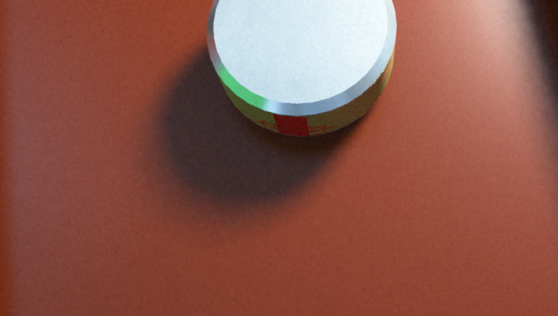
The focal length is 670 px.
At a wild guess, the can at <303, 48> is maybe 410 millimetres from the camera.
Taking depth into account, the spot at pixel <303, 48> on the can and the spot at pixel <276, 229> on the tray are 82 millimetres apart.
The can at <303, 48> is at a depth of 293 millimetres.
